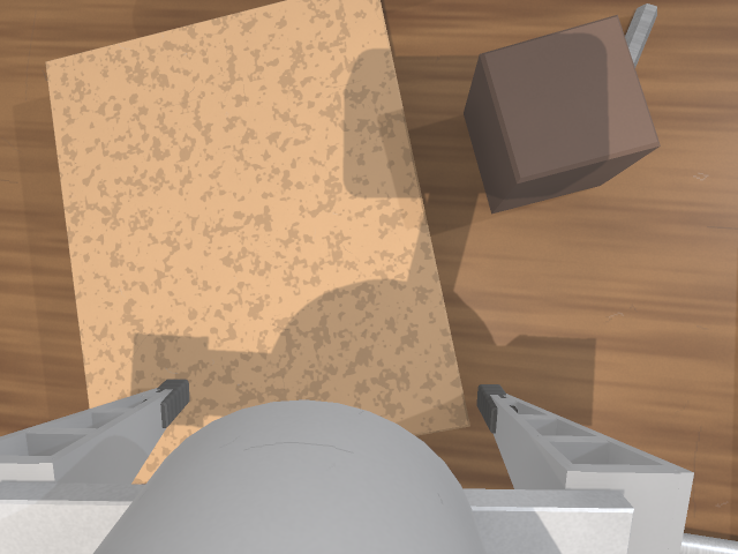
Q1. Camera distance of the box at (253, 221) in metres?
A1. 0.16 metres

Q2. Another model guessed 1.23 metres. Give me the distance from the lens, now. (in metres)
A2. 0.16 metres

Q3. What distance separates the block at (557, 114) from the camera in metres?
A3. 0.13 metres

